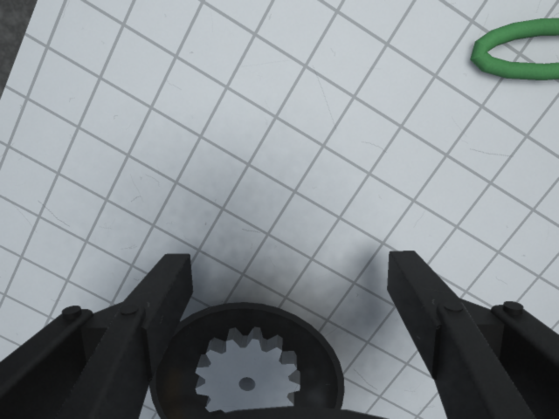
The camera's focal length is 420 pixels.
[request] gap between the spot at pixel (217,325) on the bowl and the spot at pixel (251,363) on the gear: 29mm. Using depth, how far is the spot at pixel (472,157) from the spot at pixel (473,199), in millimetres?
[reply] The distance from the spot at pixel (472,157) to the spot at pixel (473,199) is 23mm.
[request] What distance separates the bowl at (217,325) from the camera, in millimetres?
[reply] The bowl at (217,325) is at a depth of 245mm.
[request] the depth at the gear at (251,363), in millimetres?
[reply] The range from the camera to the gear at (251,363) is 238mm.
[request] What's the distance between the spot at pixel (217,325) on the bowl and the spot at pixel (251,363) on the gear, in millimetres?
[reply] The direct distance between the spot at pixel (217,325) on the bowl and the spot at pixel (251,363) on the gear works out to 29mm.
